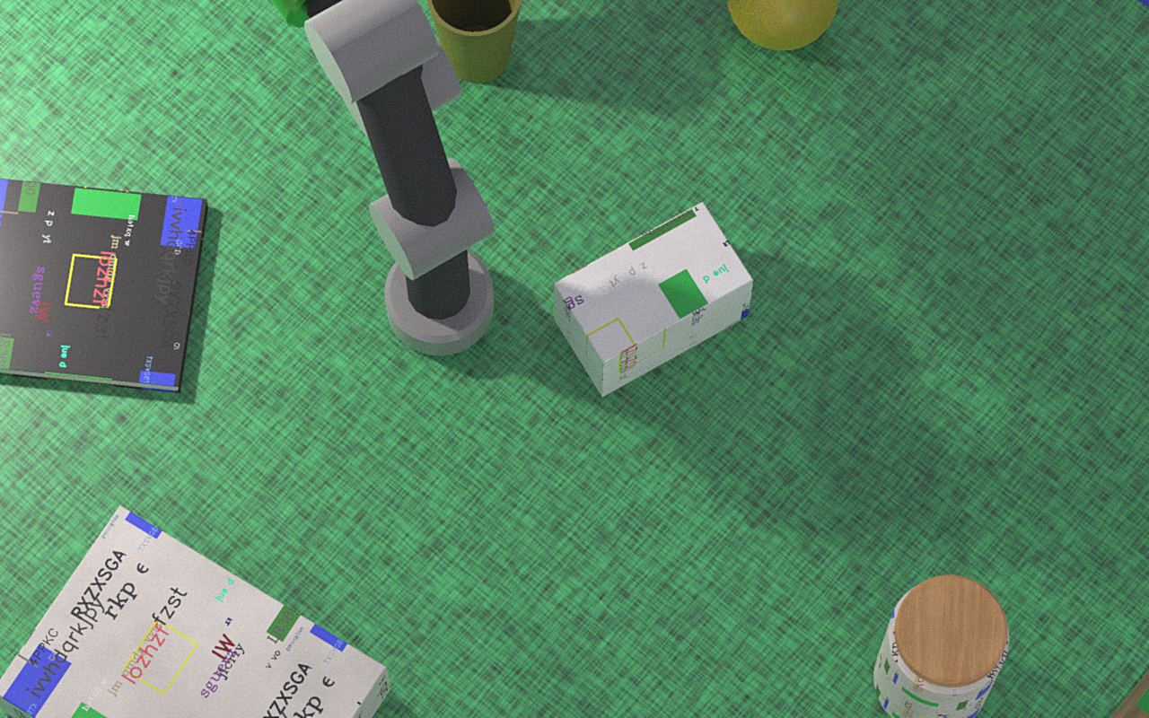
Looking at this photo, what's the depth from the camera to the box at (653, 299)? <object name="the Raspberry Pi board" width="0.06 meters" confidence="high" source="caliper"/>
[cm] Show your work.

True size ≈ 13.4 cm
Opposite edges: (570, 344), (735, 252)
Size in pixels = sqrt((735 - 570)^2 + (344 - 252)^2) = 189 px
Focal length ≈ 3490 px
Depth = focal length * true size / size in pixels = 3490 * 13.4 / 189 = 247.4 cm
